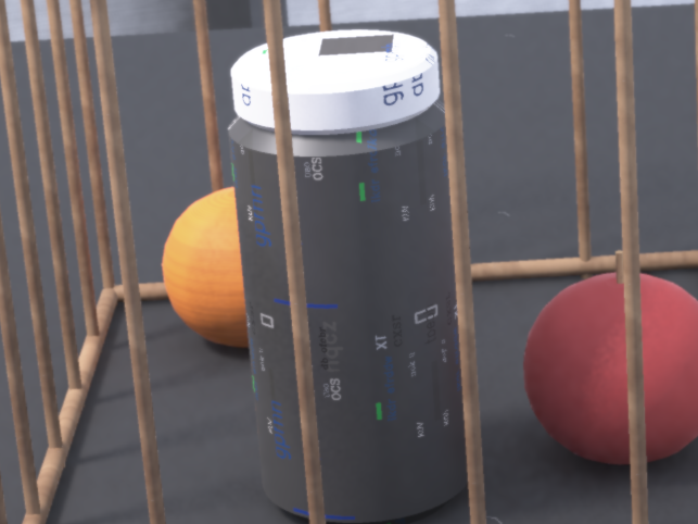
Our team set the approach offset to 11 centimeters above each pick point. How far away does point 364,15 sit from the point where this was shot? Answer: 377.5 centimeters.
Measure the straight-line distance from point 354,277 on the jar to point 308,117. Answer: 4.9 centimeters.
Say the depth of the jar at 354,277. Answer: 68.4 centimeters.
